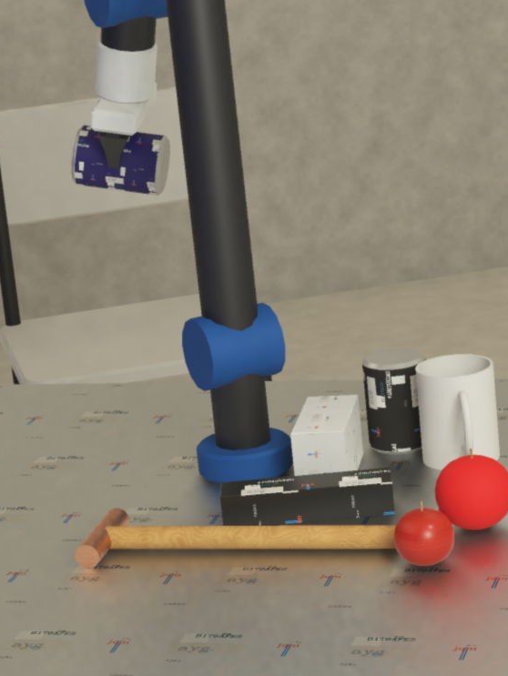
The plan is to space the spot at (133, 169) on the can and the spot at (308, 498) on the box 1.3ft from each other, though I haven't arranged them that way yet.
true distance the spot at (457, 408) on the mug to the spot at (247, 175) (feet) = 11
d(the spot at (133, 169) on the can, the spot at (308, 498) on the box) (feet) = 1.8
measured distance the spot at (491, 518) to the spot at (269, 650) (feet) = 1.1
